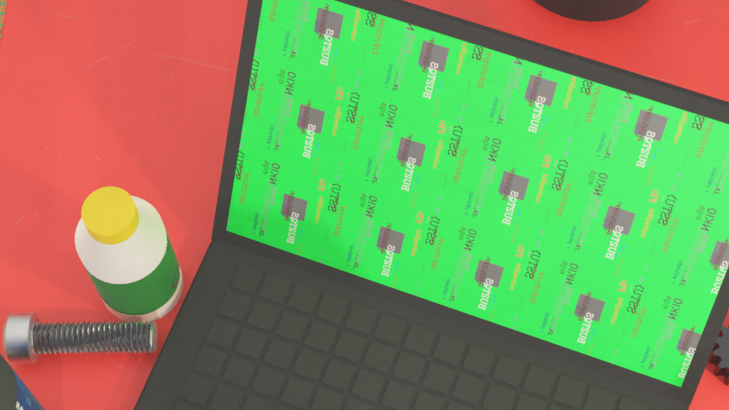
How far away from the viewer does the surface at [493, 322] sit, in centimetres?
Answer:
~86.6 cm.
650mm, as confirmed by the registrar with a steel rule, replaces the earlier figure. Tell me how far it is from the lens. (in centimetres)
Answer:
65 cm.
